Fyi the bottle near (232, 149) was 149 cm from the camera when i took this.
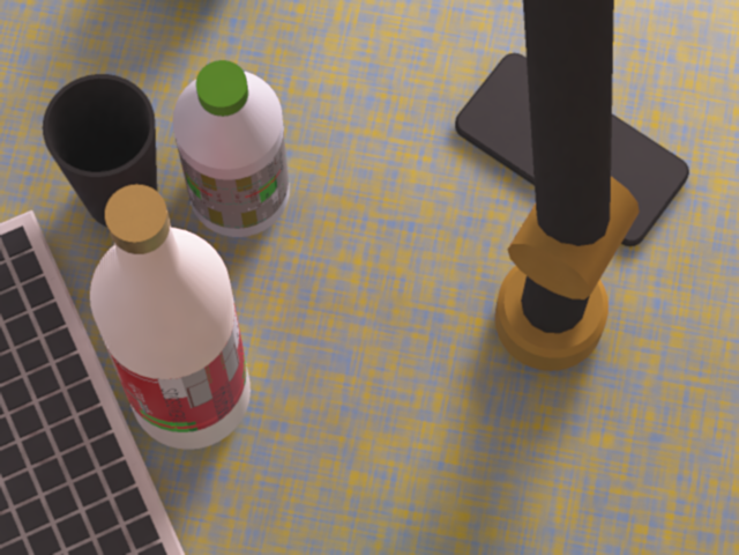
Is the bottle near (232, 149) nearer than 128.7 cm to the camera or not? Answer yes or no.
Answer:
no
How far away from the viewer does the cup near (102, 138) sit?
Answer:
161.1 cm
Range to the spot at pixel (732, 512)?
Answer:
155.6 cm
